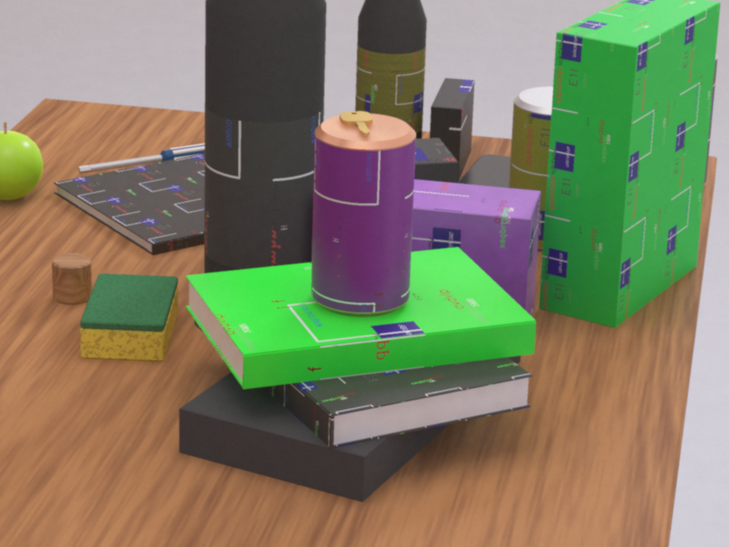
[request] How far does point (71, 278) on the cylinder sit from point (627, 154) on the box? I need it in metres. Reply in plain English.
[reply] 0.42 m or so.
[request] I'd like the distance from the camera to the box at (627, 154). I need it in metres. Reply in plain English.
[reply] Its depth is about 1.6 m.
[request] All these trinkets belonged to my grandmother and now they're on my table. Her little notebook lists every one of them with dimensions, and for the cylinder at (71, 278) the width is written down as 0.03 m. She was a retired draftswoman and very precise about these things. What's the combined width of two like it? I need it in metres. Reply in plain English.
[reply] That would be 0.06 m.
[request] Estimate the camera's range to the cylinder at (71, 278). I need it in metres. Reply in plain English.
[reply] 1.74 m from the camera.
